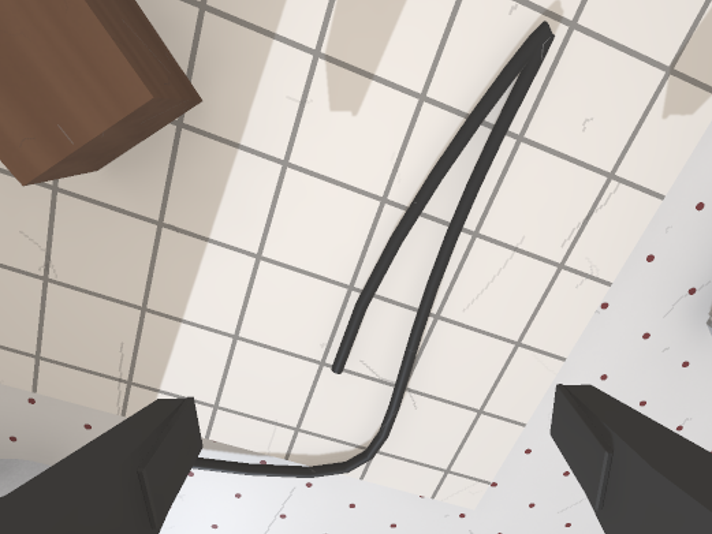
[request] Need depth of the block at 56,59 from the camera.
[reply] 3 inches
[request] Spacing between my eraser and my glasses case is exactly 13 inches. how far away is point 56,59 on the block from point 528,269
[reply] 5 inches
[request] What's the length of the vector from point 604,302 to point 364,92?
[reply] 4 inches
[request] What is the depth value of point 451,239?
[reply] 4 inches
